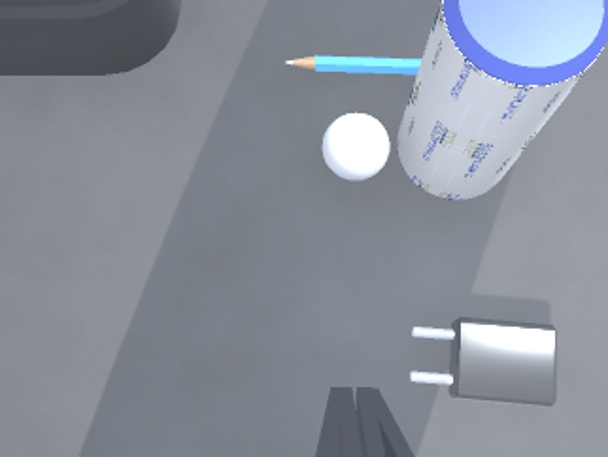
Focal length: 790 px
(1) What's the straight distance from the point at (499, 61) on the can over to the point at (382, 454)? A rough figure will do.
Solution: ~17 centimetres.
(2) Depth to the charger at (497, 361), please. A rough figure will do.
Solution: ~33 centimetres.
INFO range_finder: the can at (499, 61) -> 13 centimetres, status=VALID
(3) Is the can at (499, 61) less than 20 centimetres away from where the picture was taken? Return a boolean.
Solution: True
